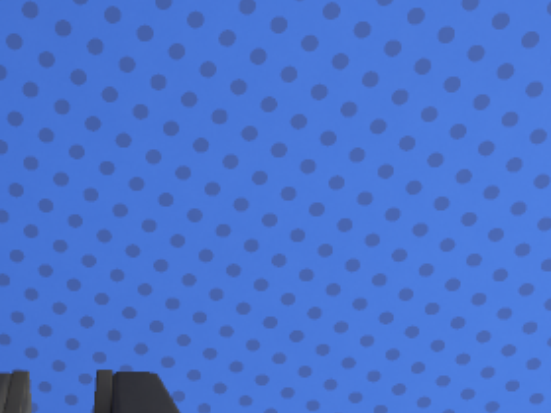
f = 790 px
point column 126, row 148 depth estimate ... 7.8 inches
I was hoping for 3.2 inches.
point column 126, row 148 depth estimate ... 7.8 inches
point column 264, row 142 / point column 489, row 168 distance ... 2.2 inches
